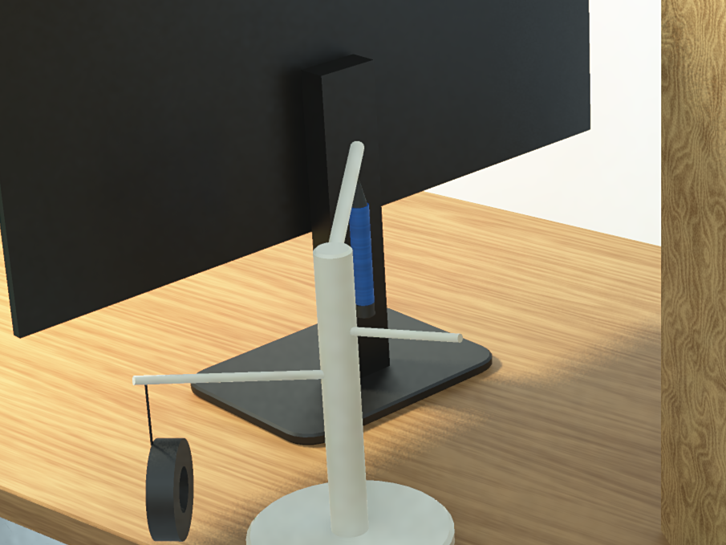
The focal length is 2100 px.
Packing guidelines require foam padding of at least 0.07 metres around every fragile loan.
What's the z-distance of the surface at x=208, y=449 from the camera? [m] 1.67
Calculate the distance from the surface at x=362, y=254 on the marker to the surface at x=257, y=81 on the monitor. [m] 0.17
